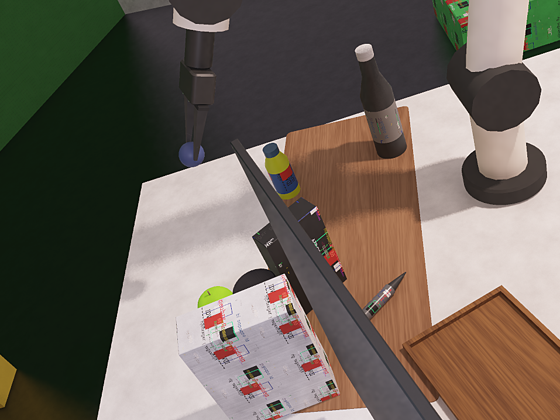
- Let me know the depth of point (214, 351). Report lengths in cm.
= 74.7
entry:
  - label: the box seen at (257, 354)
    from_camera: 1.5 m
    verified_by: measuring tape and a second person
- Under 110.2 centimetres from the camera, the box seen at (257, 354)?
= no
